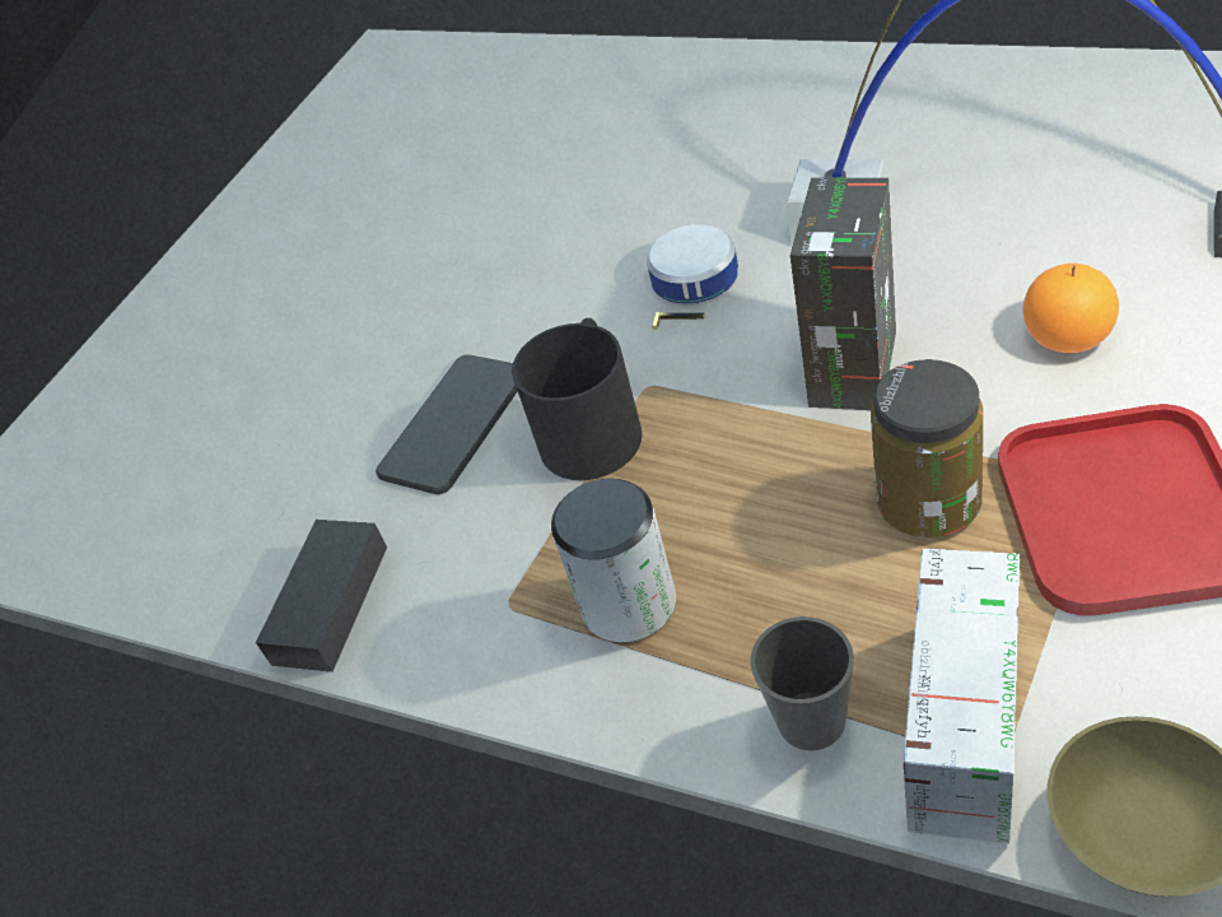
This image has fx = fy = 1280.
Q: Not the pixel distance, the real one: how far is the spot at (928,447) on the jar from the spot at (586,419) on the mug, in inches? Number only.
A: 11
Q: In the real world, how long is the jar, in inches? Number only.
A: 5.3
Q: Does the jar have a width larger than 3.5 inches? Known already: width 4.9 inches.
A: Yes
